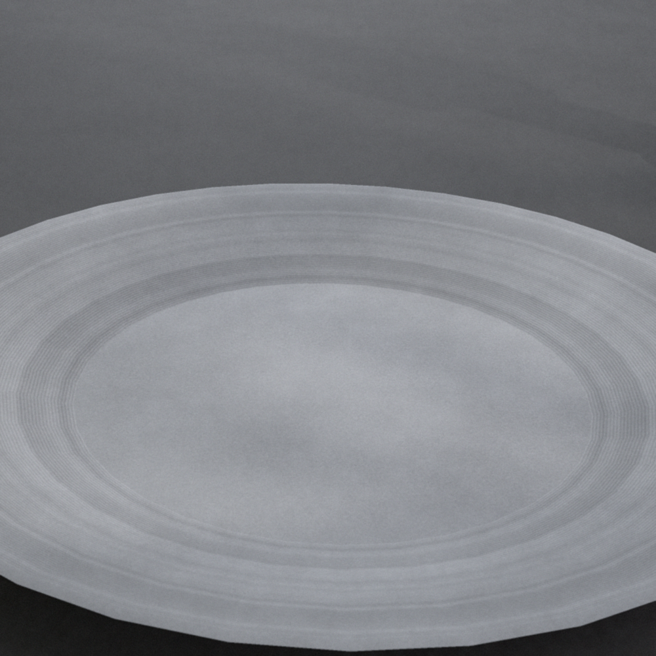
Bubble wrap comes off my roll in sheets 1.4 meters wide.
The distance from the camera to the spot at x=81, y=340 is 0.334 meters.
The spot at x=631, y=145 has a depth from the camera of 0.549 meters.
